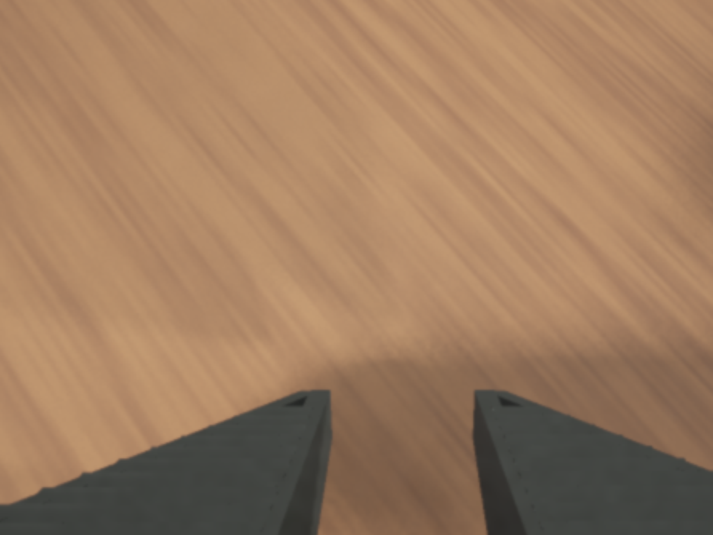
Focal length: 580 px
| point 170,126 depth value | 14cm |
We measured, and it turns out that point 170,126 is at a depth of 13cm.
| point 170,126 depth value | 13cm |
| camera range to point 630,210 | 13cm |
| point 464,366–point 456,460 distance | 2cm |
